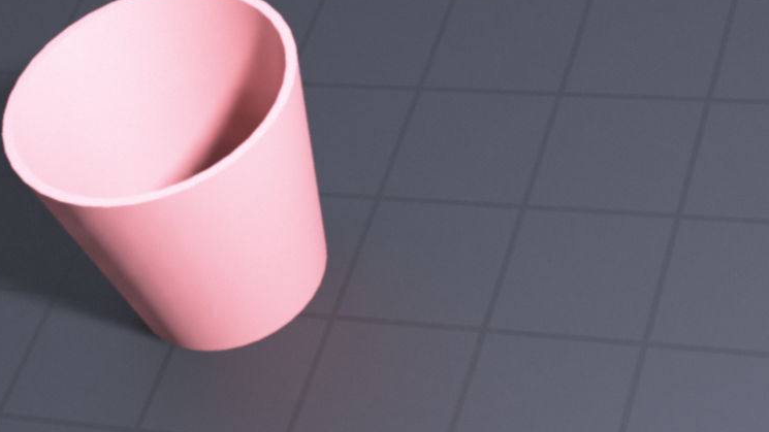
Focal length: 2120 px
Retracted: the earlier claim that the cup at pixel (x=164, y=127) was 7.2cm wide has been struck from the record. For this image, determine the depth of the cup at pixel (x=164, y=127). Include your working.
Actual size: about 10.9 cm
Opposite edges: (84, 18), (315, 289)
Size in the image = sqrt((315 - 84)^2 + (289 - 18)^2) = 356 px
Distance = focal length * actual size / size in the image = 2120 * 10.9 / 356 = 64.9 cm
